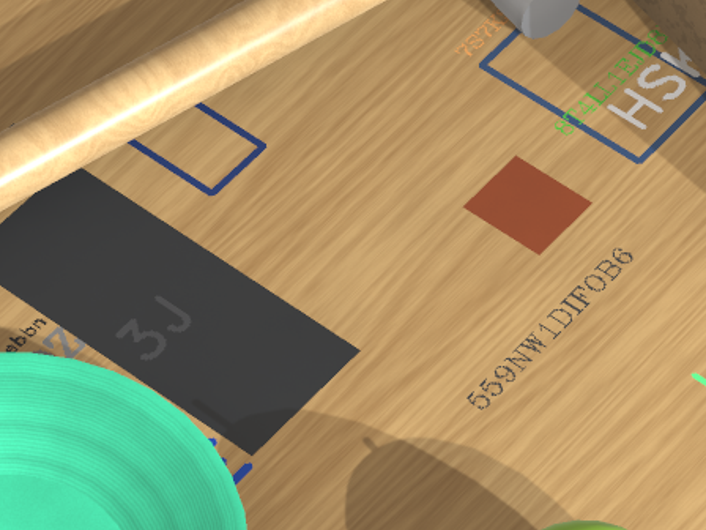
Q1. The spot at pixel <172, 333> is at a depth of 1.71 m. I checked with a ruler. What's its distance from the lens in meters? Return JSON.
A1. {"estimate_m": 1.71}

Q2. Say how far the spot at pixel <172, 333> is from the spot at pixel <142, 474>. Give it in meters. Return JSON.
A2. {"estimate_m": 0.08}

